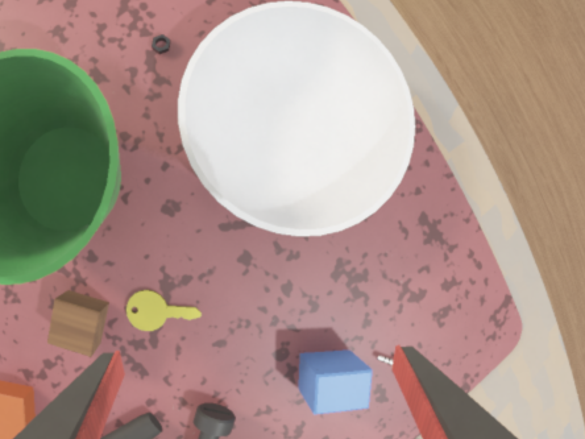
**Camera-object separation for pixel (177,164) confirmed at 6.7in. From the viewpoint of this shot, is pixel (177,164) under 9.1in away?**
yes

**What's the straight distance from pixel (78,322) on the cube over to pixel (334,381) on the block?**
4.1in

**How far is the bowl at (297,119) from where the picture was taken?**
The camera is 7in from the bowl at (297,119).

